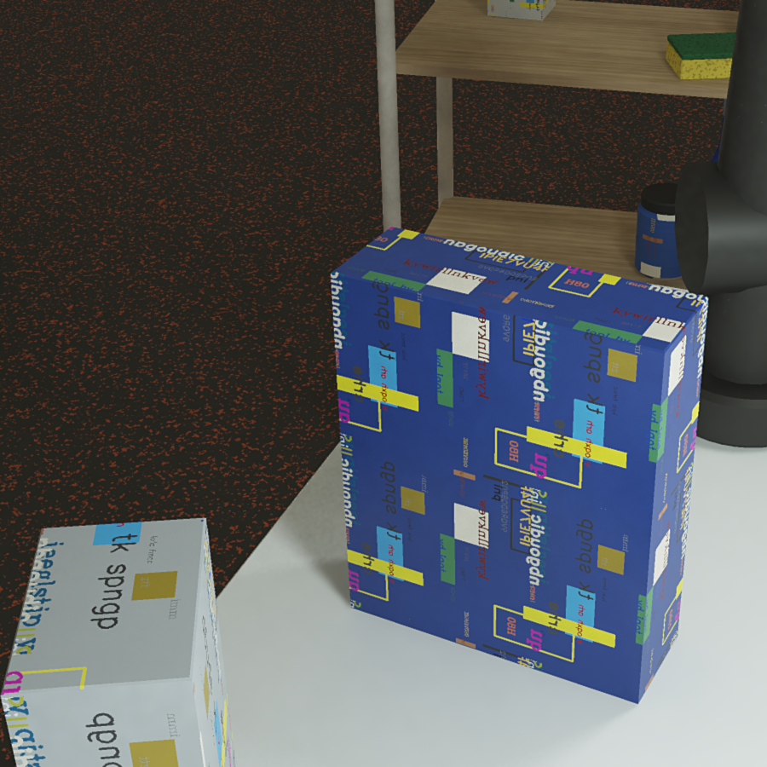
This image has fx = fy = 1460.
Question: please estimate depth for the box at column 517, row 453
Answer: About 667 mm.

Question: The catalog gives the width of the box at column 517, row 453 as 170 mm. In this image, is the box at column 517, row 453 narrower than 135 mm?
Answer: No.

